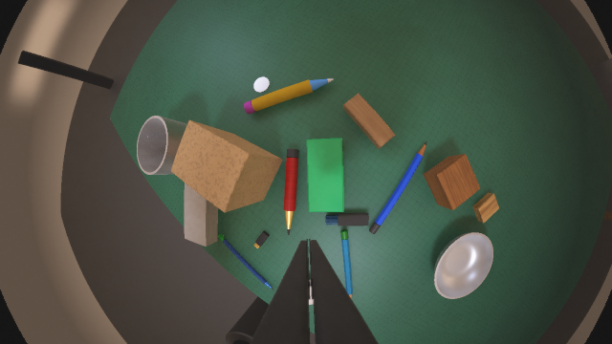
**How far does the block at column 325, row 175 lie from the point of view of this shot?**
Around 22.8cm.

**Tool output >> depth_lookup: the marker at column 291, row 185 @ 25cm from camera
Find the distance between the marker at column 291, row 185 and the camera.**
25cm.

